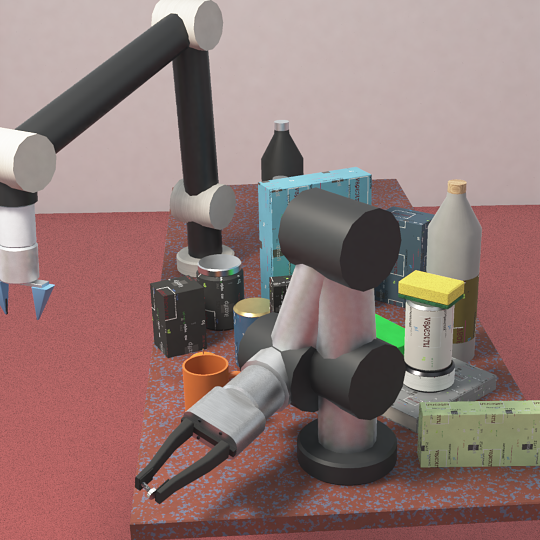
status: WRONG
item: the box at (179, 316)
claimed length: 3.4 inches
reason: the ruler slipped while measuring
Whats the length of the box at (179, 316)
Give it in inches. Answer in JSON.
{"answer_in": 5.4}
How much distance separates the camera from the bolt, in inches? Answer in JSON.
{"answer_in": 46.8}
